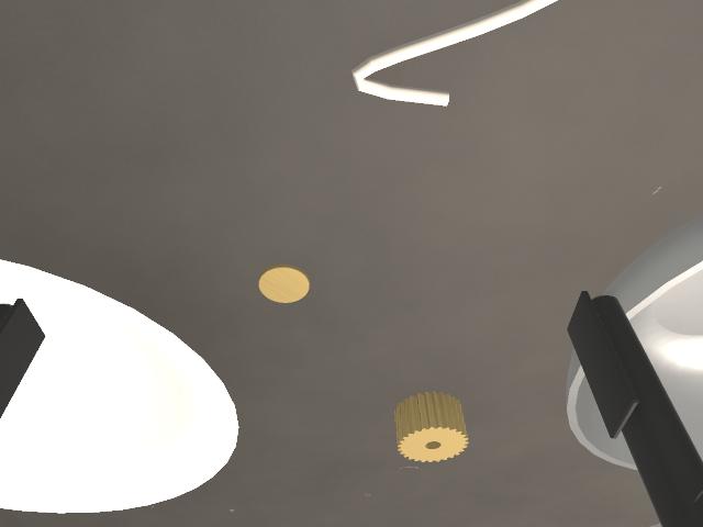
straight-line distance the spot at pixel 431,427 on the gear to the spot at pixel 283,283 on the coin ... 10.2 centimetres
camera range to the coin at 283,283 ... 20.3 centimetres
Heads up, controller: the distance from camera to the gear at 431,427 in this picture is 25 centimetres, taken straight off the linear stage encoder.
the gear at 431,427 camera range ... 25 centimetres
